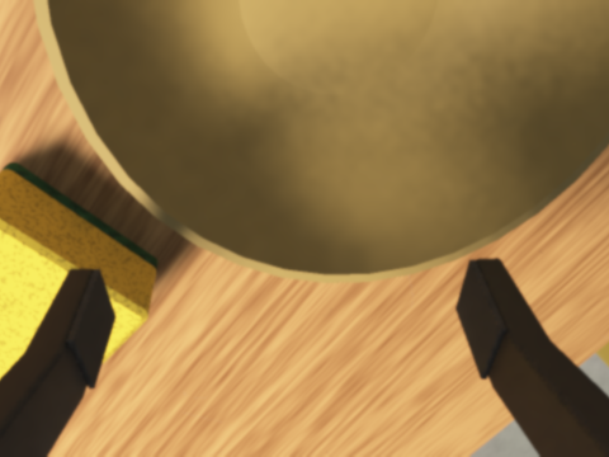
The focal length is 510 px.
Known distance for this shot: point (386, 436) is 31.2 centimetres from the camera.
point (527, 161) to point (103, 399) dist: 23.1 centimetres
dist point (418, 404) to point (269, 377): 9.2 centimetres
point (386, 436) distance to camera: 31.2 centimetres
